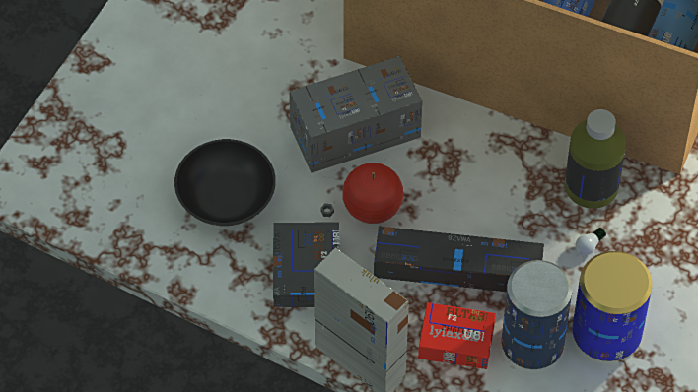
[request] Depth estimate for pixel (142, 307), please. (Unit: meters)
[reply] 3.72
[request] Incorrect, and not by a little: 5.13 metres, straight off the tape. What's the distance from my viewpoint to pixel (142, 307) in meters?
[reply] 5.13
